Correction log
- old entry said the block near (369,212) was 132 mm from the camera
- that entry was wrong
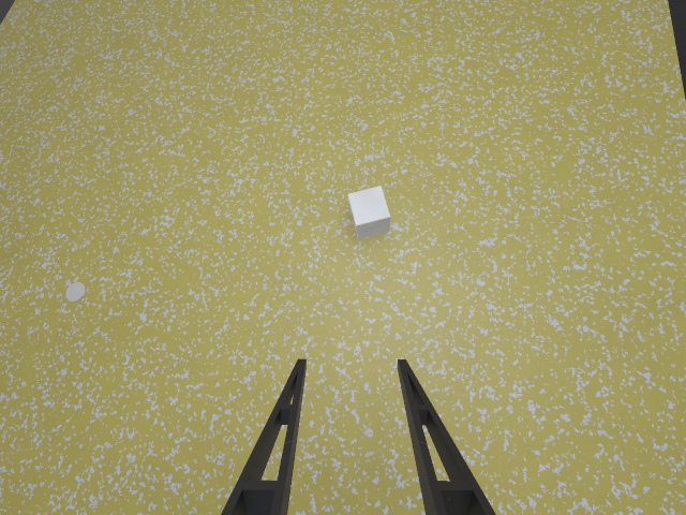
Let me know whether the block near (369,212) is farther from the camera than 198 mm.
Yes
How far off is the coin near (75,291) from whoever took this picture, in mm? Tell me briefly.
About 376 mm from the camera.
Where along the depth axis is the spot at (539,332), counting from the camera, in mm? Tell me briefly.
About 315 mm.
